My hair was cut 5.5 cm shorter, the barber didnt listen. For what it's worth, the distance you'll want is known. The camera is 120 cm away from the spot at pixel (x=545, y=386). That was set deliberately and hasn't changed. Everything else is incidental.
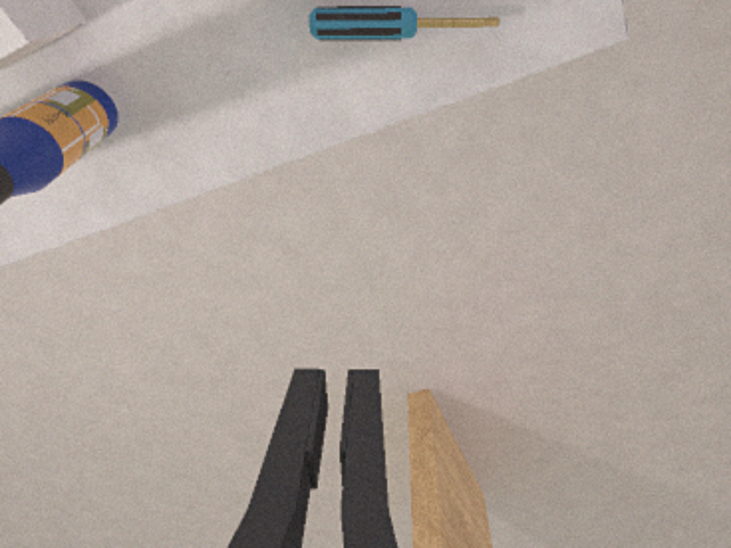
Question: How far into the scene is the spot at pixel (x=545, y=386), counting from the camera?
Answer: 120 cm.

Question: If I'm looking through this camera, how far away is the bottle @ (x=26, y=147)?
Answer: 22.8 cm.

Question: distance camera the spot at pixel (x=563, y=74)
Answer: 75.7 cm.

